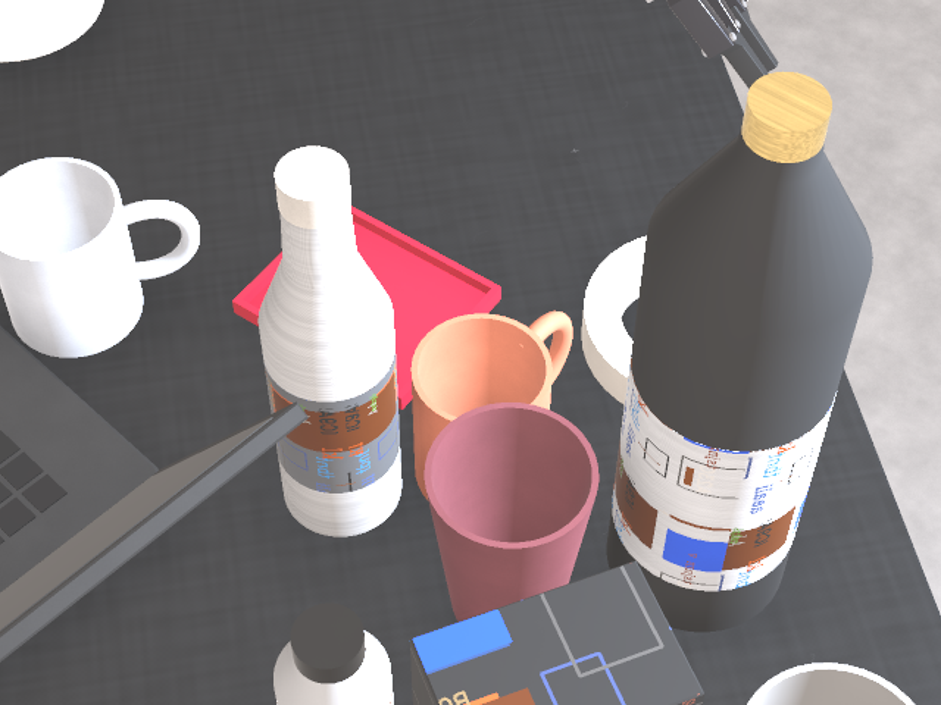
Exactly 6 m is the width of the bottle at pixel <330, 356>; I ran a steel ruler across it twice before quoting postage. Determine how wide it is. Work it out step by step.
6 m can't be right, so I'll go by the picture.
Depth ≈ 76.3 cm
Edge pixels: (261, 345), (395, 337)
Size in the image = √((395 - 261)² + (345 - 337)²) = 134 px
Focal length ≈ 1740 px
Real size = depth × size in the image / focal length = 76.3 × 134 / 1740 = 5.9 cm
